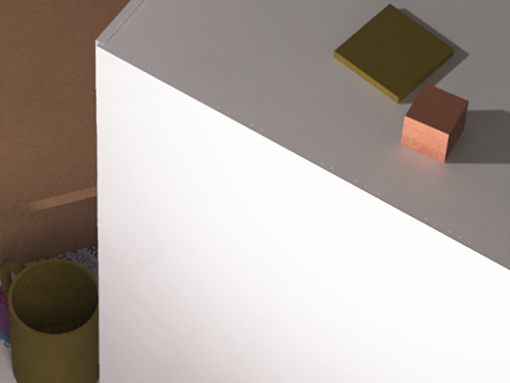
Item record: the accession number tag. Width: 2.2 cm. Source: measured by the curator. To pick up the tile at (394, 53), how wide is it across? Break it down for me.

Distance ~ 176.0 cm
Opposite edges: (360, 28), (427, 77)
Size in pixels = sqrt((427 - 360)**2 + (77 - 28)**2) = 83 px
Focal length ~ 2780 px
Physical size = distance * size in pixels / focal length = 176.0 * 83 / 2780 = 5.3 cm
